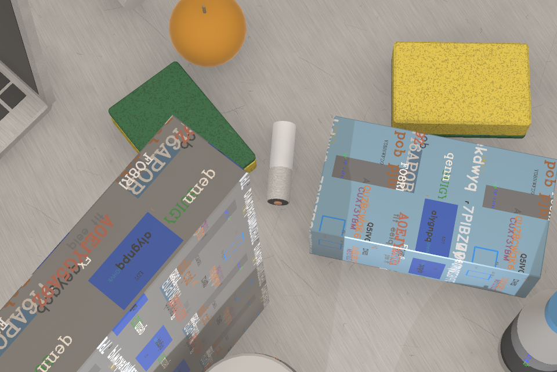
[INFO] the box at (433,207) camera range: 0.87 m
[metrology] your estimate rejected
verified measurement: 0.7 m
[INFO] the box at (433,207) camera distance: 0.7 m
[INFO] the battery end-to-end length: 0.05 m
